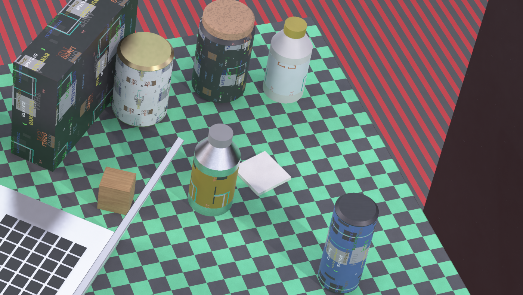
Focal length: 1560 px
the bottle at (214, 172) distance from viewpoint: 1.92 m
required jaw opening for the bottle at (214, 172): 0.06 m
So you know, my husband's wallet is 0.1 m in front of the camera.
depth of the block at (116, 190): 1.93 m
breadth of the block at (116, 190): 0.04 m
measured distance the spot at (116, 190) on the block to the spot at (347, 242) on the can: 0.3 m
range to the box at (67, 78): 1.9 m
